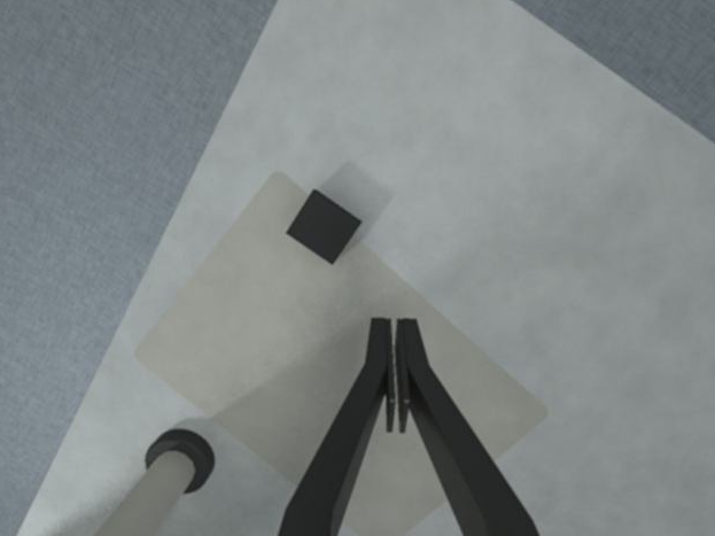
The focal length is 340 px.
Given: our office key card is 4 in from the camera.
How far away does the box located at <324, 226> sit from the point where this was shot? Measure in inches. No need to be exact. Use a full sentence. The box located at <324, 226> is at a depth of 15 in.
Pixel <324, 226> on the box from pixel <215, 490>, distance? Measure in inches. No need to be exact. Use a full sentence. From pixel <324, 226> on the box to pixel <215, 490> it is 16 in.
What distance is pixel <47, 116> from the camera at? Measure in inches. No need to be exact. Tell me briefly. The range from the camera to pixel <47, 116> is 49 in.
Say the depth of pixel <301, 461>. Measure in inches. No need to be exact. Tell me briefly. The range from the camera to pixel <301, 461> is 18 in.
